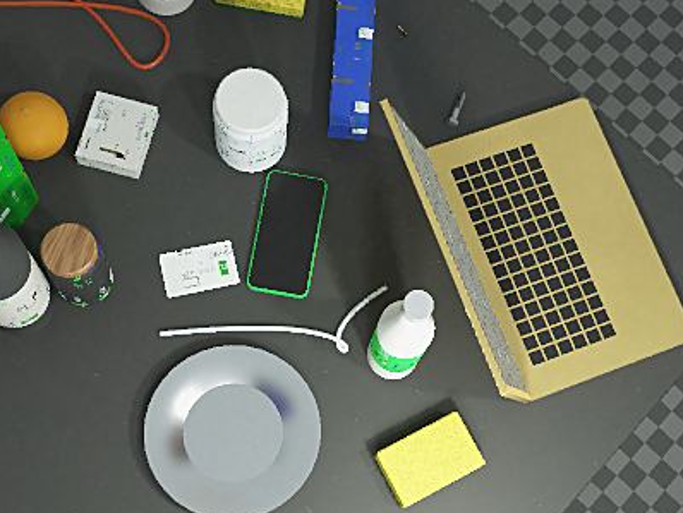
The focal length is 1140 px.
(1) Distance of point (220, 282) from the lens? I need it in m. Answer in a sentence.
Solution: It's roughly 1.35 meters from the lens.
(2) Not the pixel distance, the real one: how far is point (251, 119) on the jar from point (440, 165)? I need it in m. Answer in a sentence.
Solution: The distance is about 0.26 meters.
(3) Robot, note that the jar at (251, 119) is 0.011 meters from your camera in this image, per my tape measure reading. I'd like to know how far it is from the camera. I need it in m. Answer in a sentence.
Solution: About 1.29 meters, going by the photo. Is 0.011 meters a typo?
